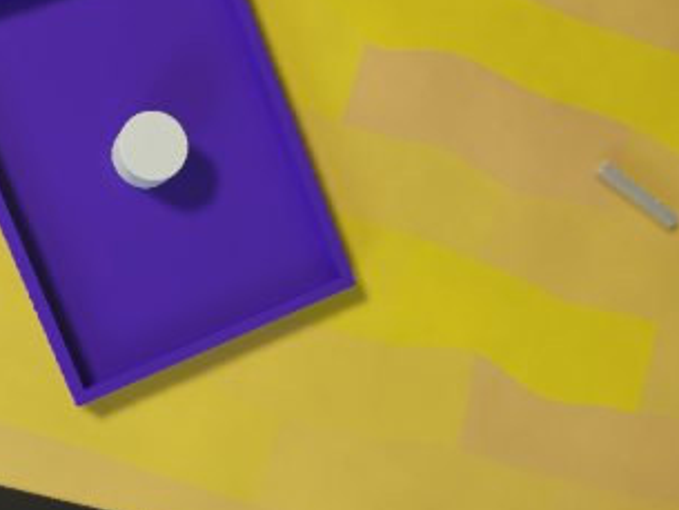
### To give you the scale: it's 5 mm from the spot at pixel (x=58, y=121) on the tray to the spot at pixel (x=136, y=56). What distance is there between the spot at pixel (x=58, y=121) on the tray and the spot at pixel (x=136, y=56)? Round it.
That 5 mm doesn't fit this picture. I'd estimate 5cm.

